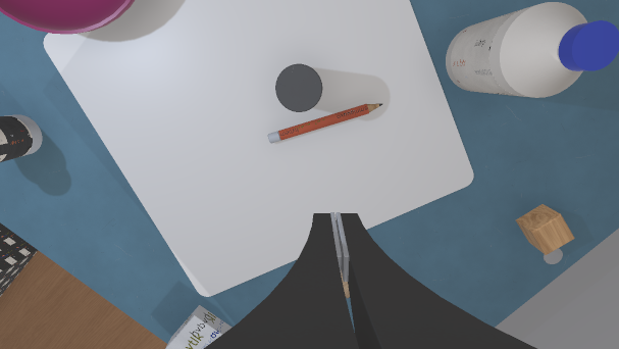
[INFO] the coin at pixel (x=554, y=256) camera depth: 17.5 in
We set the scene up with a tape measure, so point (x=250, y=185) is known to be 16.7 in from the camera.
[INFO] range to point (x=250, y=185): 16.7 in
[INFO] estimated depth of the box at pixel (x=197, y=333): 17.9 in
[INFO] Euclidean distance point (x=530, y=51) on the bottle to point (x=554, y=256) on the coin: 12 in
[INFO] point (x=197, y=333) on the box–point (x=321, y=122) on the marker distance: 12 in
